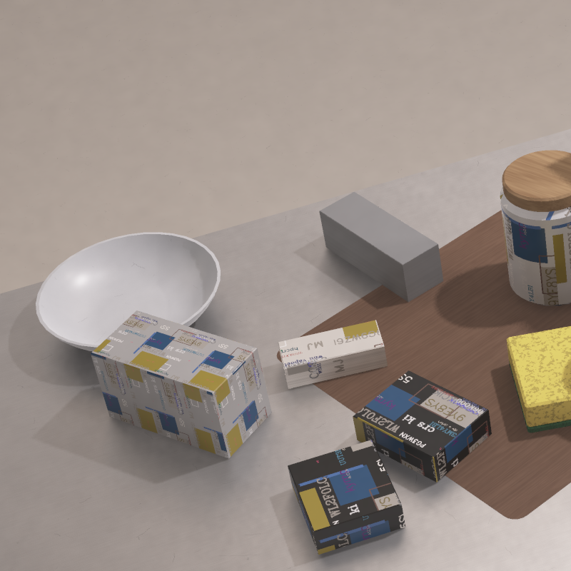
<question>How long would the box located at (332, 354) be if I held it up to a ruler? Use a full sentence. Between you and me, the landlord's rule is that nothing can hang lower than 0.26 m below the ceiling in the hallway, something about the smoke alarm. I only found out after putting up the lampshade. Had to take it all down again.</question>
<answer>The span of the box located at (332, 354) along its longest direction is 0.09 m.</answer>
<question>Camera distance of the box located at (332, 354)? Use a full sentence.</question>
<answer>The camera depth at the box located at (332, 354) is 1.58 m.</answer>
